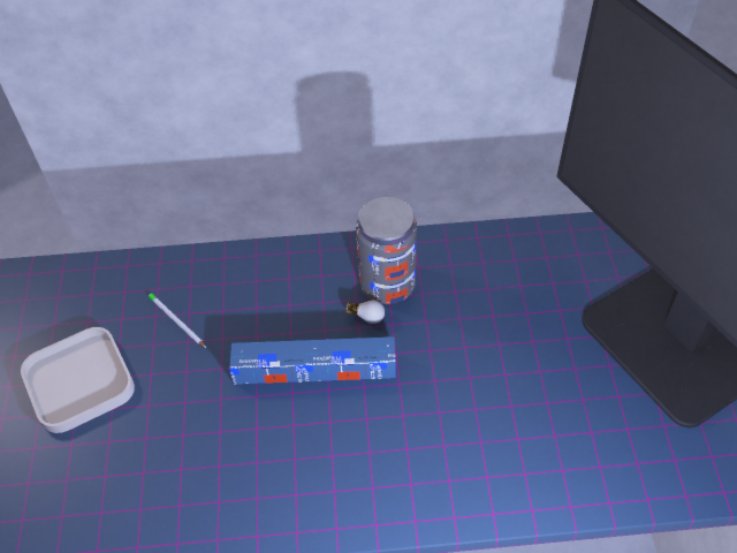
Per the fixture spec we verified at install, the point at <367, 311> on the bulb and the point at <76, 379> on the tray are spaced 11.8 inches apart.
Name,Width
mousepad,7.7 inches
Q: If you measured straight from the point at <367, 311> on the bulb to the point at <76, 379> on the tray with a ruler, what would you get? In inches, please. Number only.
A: 11.8
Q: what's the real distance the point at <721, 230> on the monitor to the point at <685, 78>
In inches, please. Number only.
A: 5.3
